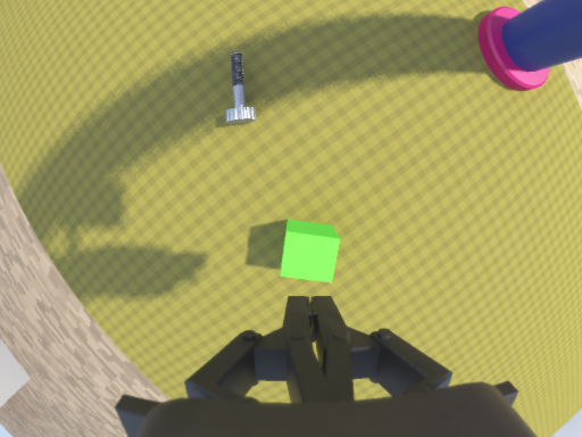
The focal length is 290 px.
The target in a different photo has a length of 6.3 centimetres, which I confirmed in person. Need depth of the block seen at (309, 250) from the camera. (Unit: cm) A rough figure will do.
It's 20 centimetres away.
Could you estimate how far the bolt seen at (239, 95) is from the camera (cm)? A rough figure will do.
Approximately 21 centimetres.
